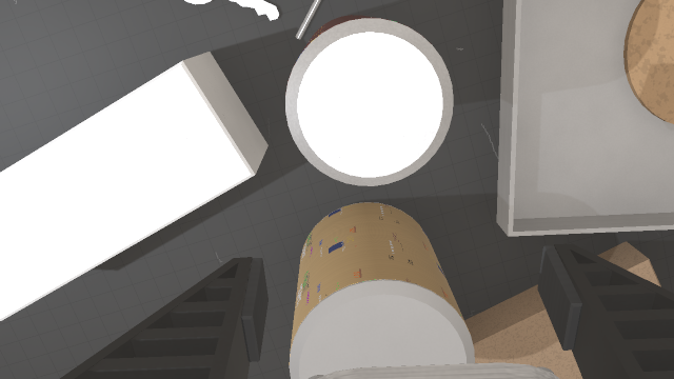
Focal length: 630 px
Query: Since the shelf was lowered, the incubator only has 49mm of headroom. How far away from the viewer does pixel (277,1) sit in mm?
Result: 314
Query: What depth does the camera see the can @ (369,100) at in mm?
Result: 194
